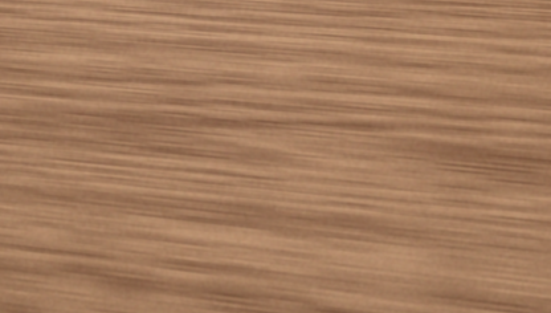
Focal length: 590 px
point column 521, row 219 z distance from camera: 0.149 m
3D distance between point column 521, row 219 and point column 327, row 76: 0.071 m
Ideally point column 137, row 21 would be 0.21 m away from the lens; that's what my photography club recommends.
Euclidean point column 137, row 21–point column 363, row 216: 0.102 m
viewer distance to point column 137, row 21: 0.202 m
